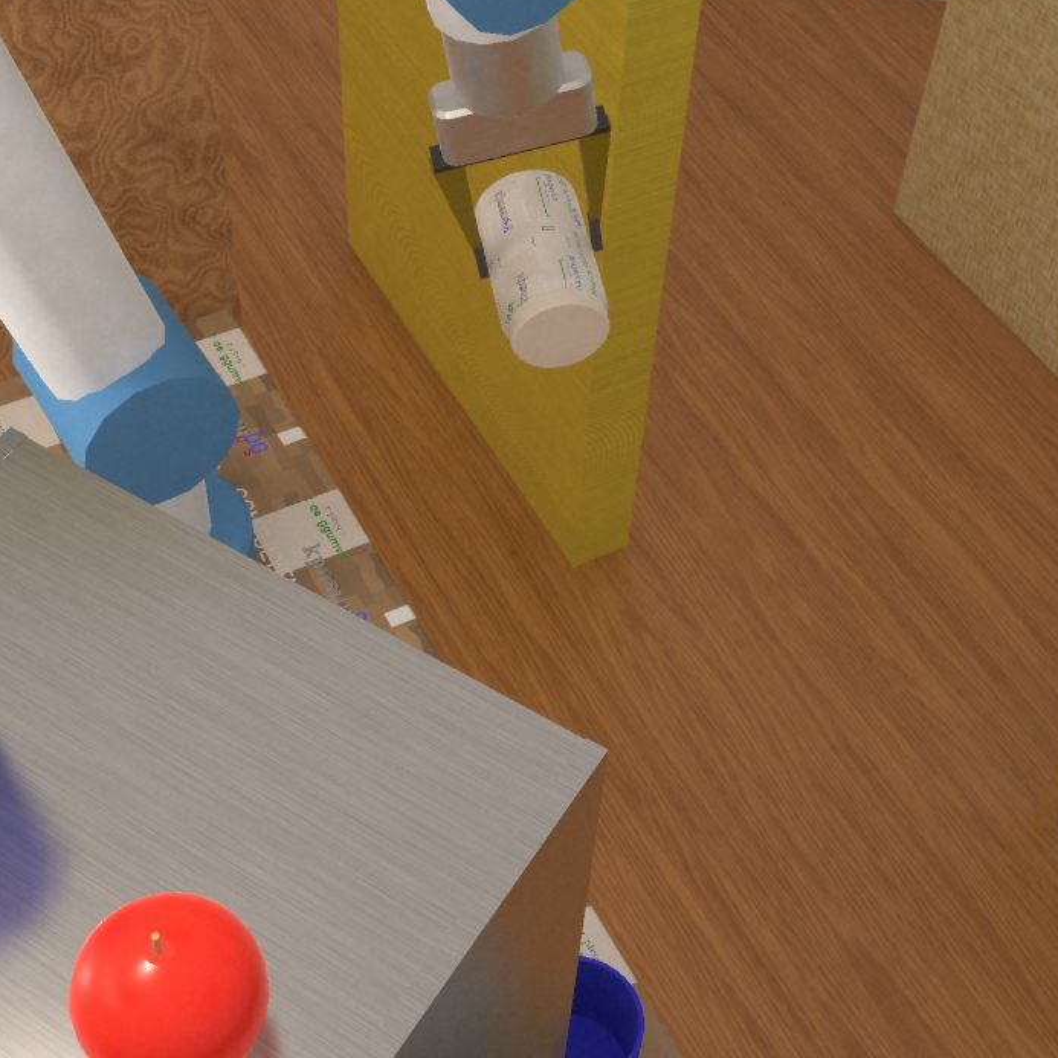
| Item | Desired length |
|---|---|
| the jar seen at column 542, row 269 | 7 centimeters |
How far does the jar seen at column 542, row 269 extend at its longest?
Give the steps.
Depth: about 125.6 cm
Opposite edges: (519, 173), (567, 364)
Span in the image = sqrt((567 - 519)^2 + (364 - 173)^2) = 197 px
Focal length: about 1760 px
Actual span = depth * span in the image / focal length = 125.6 * 197 / 1760 = 14.1 cm
